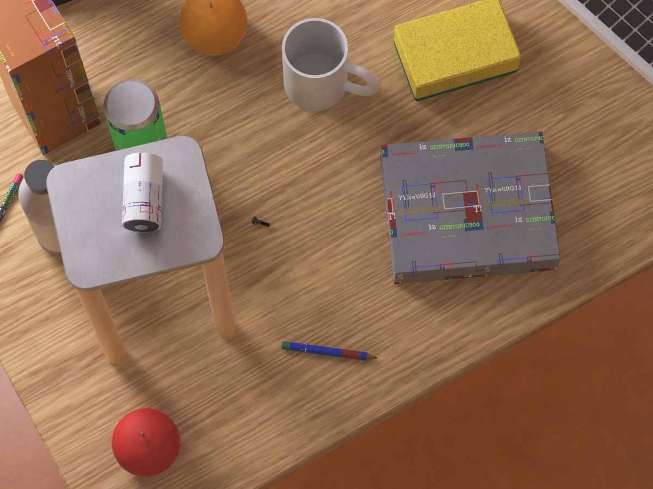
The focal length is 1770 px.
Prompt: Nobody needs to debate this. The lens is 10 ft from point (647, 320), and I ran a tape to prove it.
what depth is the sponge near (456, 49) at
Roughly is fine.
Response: It's 7 ft away.

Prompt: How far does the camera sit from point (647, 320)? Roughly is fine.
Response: 10 ft, going by the figure you gave.

